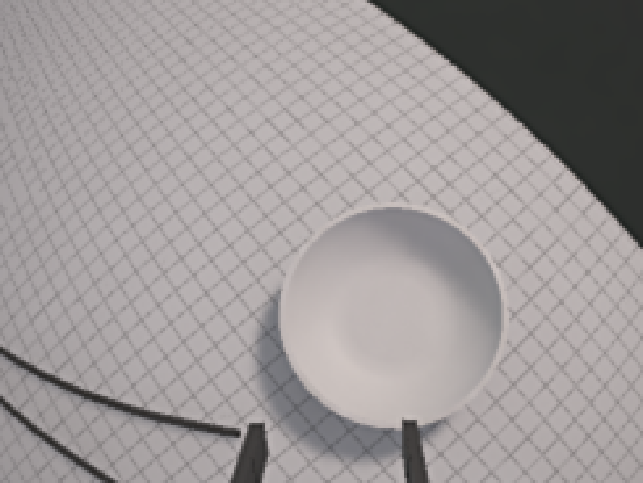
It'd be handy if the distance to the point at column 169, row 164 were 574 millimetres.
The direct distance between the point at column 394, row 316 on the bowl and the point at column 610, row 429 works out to 149 millimetres.
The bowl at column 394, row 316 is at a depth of 245 millimetres.
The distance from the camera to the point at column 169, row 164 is 297 millimetres.
